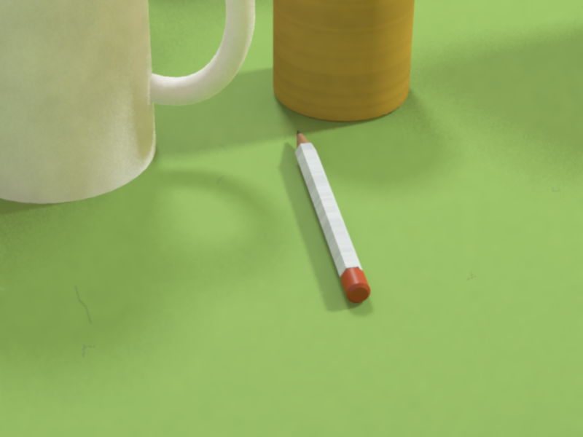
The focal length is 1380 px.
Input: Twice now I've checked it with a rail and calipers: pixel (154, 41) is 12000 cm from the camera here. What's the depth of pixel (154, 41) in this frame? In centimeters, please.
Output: That 12000 cm doesn't fit this picture. I'd estimate 57.6 cm.
